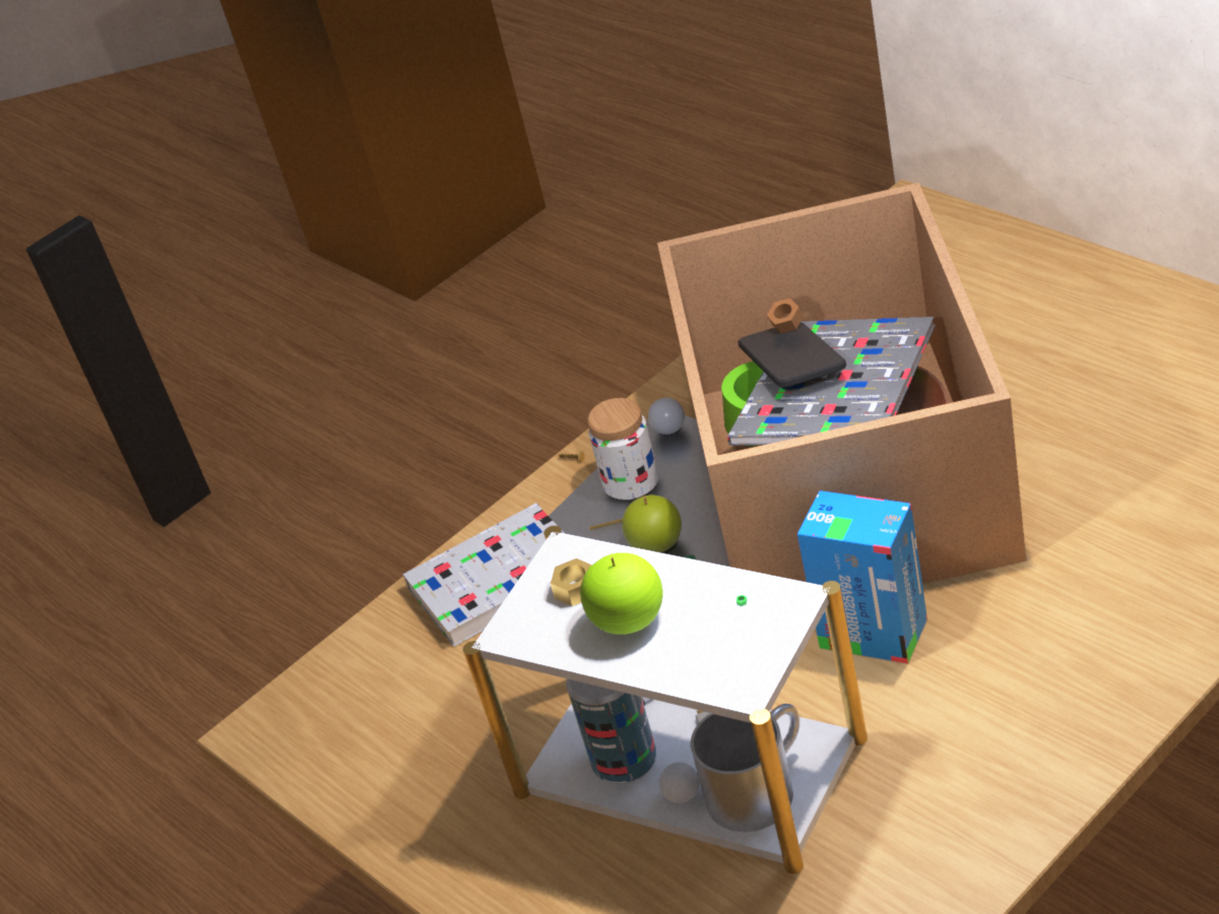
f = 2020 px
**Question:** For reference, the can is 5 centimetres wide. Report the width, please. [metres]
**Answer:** 0.05 meters

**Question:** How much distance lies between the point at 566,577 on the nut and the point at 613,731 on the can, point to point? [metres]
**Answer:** 0.12 meters

